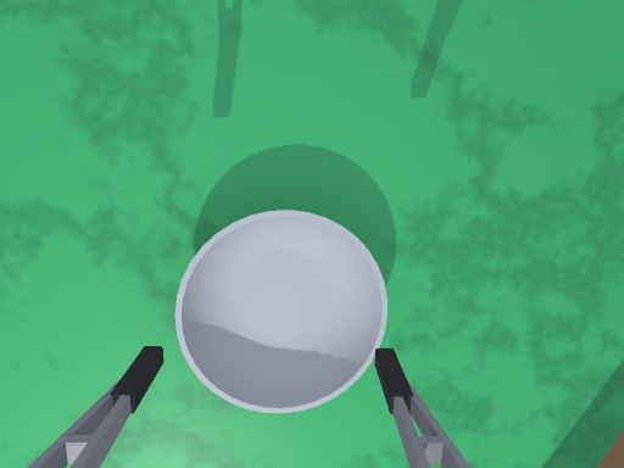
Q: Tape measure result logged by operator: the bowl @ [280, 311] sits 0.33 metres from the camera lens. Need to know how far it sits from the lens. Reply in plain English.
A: The depth is 0.33 metres.
